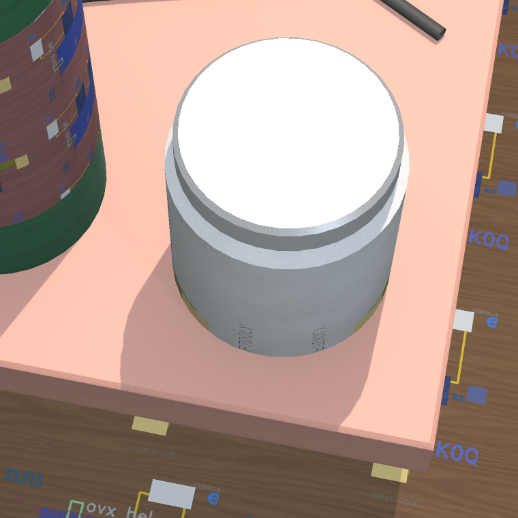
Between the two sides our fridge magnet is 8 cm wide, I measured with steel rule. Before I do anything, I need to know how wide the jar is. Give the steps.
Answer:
Depth: about 56.4 cm
Edges: (165, 175), (400, 217)
Apparent span = sqrt((400 - 165)^2 + (217 - 175)^2) = 239 px
Focal length: about 1600 px
Actual span = depth * apparent span / focal length = 56.4 * 239 / 1600 = 8.4 cm
